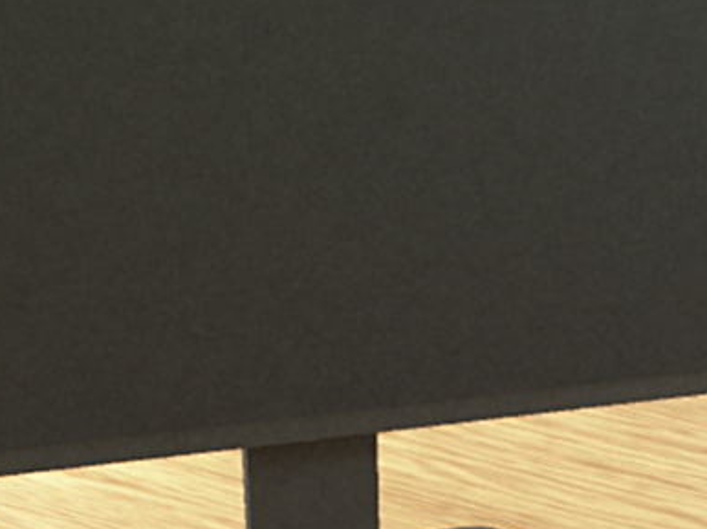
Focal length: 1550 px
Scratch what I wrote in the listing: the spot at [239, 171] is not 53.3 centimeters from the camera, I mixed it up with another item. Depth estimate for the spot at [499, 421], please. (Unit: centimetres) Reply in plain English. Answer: Roughly 89 centimeters.
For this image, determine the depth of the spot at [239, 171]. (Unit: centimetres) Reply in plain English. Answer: That's 58.9 centimeters.
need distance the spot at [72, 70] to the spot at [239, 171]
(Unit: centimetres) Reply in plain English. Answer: They're about 7.2 centimeters apart.
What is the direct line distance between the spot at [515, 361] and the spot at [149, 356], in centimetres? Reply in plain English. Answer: That's roughly 14.9 centimeters.
